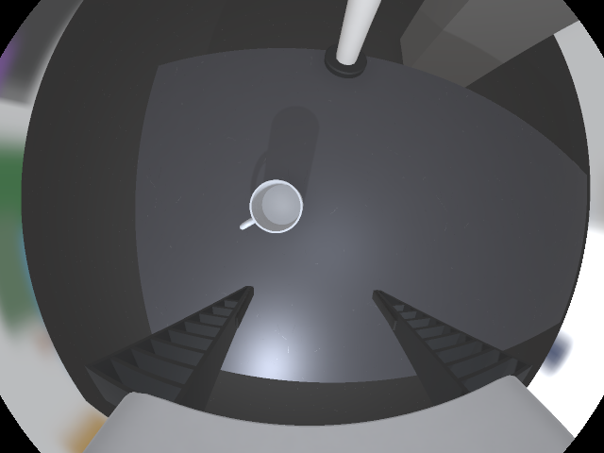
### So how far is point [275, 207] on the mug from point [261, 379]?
About 156.4 cm.

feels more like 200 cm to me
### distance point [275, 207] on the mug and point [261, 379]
About 156.4 cm.

